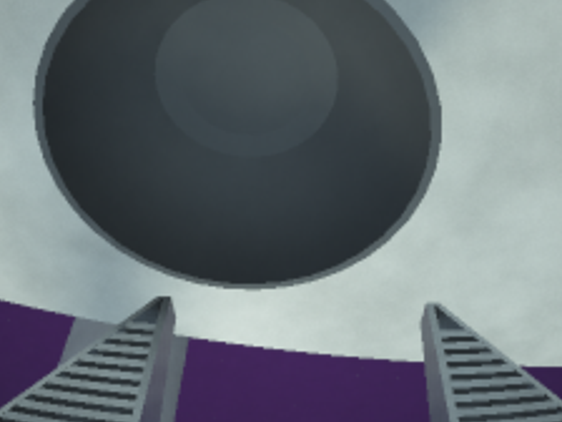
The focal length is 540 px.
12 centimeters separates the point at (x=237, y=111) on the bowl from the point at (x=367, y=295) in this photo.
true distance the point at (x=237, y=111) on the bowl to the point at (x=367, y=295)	12 centimeters
